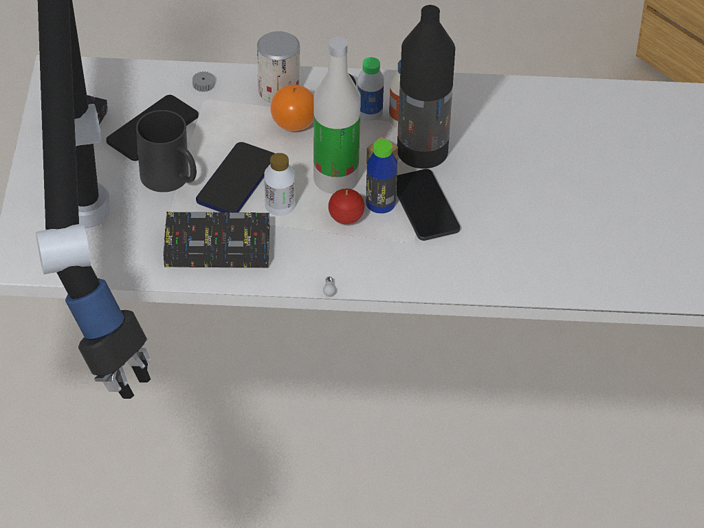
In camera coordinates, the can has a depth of 11.6 feet.
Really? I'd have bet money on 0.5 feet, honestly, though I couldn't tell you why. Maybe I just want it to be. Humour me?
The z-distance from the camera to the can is 11.6 feet.
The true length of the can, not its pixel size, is 0.3 feet.
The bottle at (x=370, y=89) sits 11.6 feet from the camera.
